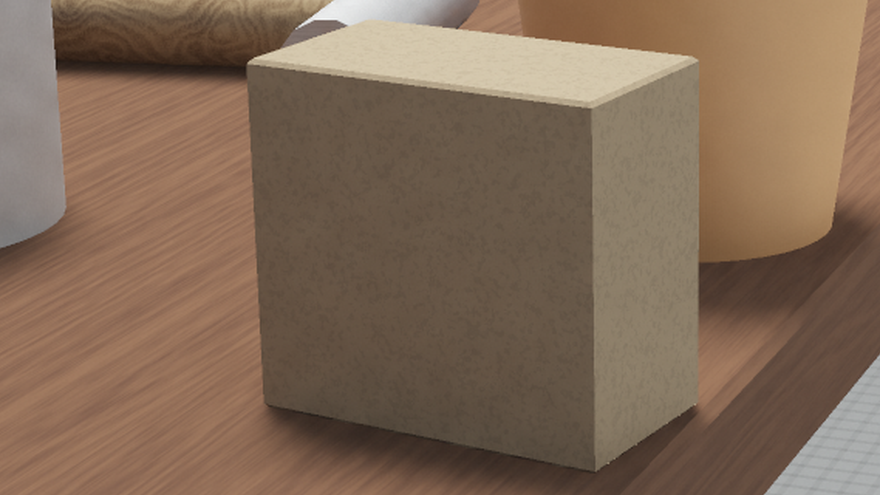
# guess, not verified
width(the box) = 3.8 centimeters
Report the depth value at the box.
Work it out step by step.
True size ≈ 7.6 cm
Endpoints: (255, 245), (698, 245)
Size in pixels = 698 - 255 = 443 px
Focal length ≈ 2630 px
Distance = focal length × true size / size in pixels = 2630 × 7.6 / 443 = 45.1 cm
